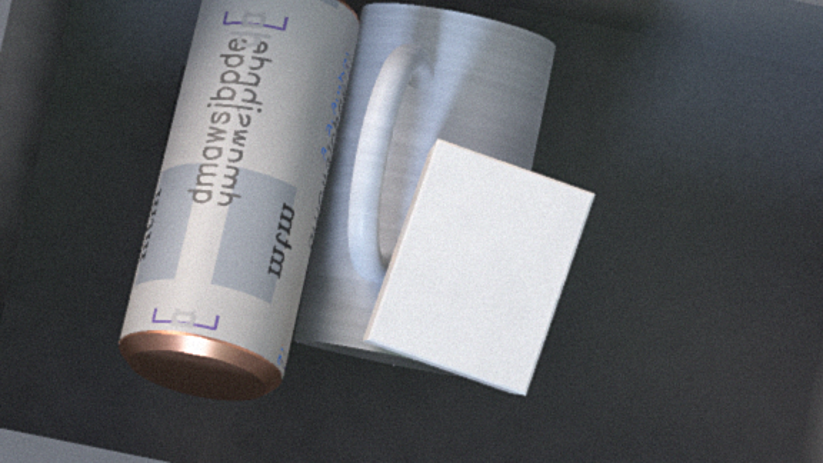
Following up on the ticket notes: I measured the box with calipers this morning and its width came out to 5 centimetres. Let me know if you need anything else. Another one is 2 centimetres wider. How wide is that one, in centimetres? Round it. 7 centimetres.
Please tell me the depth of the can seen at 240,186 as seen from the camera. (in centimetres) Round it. Approximately 97 centimetres.
